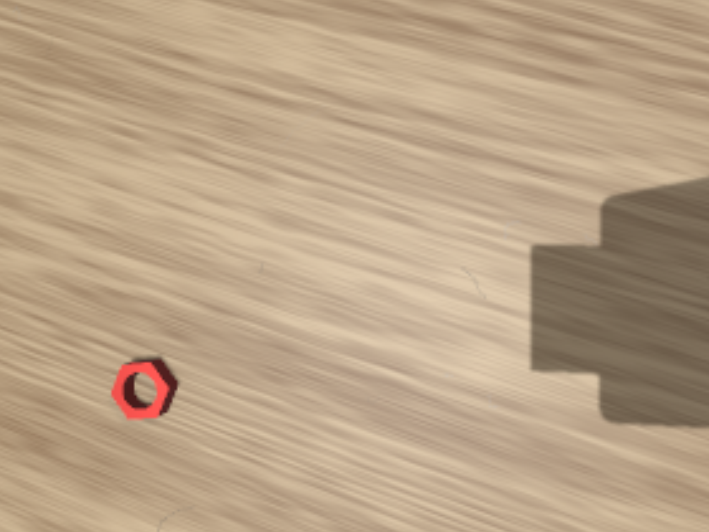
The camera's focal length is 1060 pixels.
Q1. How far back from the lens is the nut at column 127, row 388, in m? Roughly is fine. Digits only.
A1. 0.38

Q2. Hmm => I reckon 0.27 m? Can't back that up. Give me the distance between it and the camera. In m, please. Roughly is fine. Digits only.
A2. 0.38

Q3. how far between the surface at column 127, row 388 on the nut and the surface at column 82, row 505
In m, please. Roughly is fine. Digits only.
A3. 0.05

